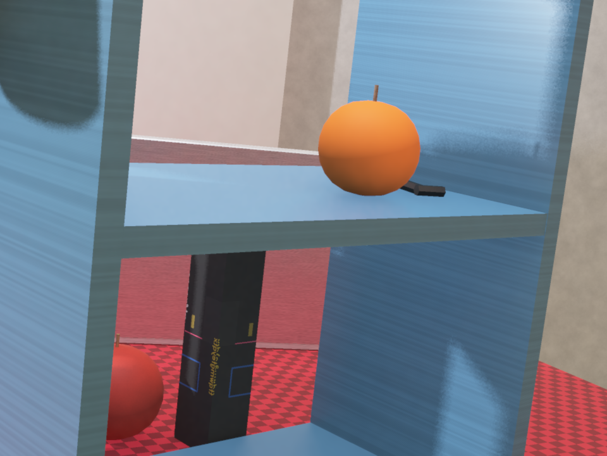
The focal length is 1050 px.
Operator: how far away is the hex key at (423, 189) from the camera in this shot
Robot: about 68.4 centimeters
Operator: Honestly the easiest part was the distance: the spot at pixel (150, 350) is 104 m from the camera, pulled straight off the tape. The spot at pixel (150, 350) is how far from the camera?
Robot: Roughly 104 centimeters. The 104 m figure must have the wrong number or unit.
